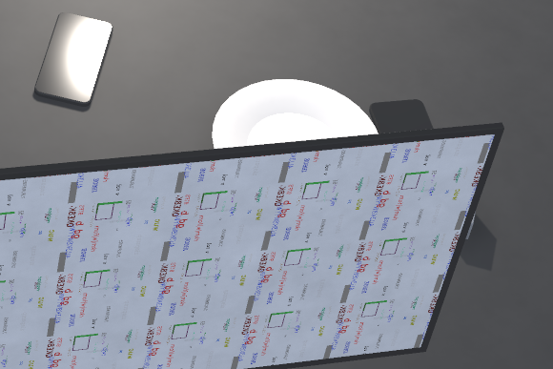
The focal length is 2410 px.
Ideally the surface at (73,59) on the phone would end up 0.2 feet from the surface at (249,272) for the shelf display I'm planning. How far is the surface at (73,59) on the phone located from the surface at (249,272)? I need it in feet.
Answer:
roughly 2.2 feet
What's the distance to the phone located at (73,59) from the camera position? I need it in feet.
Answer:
roughly 10.1 feet
